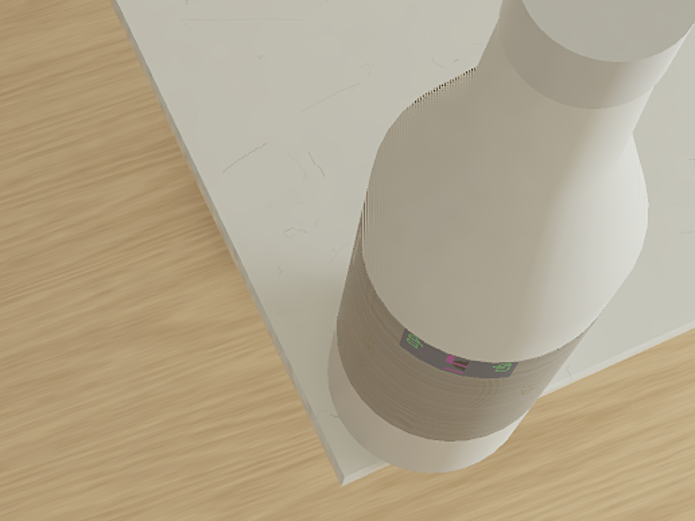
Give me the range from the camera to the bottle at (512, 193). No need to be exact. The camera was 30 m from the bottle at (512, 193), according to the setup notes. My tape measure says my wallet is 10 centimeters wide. About 30 centimeters, going by the photo. Is 30 m a typo?
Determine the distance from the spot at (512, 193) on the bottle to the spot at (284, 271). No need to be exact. Approx. 19 centimeters
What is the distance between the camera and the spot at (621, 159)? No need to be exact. Approx. 30 centimeters
